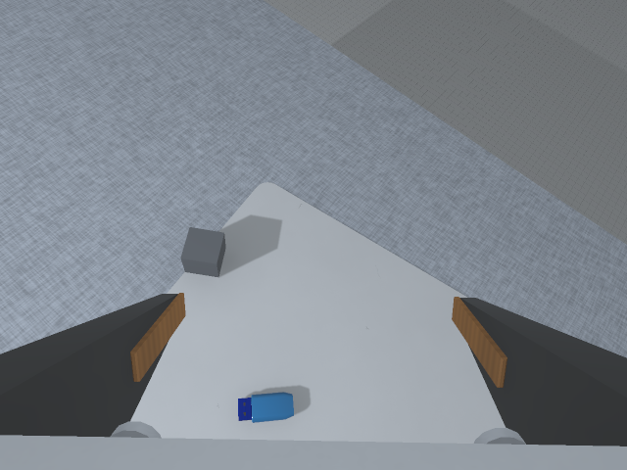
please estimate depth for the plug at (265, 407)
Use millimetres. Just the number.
286
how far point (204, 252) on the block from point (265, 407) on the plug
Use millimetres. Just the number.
118
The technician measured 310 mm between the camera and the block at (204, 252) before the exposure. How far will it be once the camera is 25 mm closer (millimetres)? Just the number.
285
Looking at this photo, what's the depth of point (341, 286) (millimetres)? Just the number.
341
